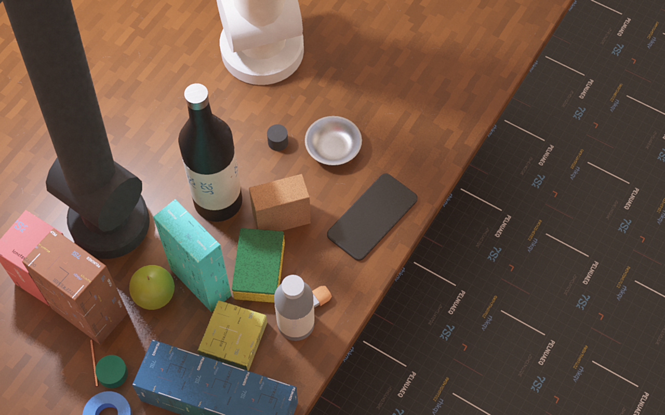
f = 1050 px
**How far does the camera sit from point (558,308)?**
2.22 meters

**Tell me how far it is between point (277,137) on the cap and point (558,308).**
0.86 meters

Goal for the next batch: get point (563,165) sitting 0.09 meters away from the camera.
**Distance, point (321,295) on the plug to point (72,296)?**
0.36 meters

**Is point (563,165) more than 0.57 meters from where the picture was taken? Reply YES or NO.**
YES

